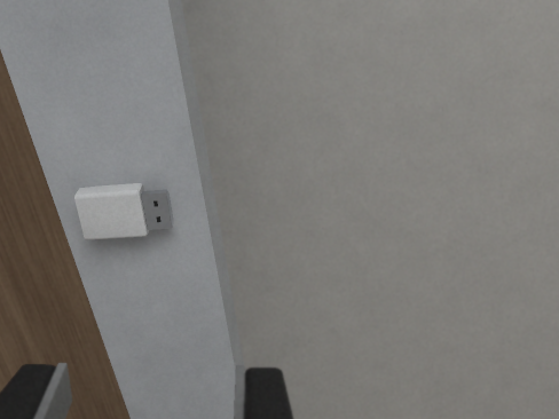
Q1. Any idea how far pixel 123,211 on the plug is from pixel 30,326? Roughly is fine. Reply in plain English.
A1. 0.07 m or so.

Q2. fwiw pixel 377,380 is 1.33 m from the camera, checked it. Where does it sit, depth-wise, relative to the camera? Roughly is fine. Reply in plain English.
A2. I'll go with the given 1.33 m.

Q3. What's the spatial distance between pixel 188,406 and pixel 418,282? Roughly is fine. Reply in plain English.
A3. It comes to 1.01 m.

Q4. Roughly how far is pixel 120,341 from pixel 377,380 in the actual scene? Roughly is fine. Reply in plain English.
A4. It comes to 1.18 m.

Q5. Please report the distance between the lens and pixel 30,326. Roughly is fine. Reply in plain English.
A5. The depth is 0.23 m.

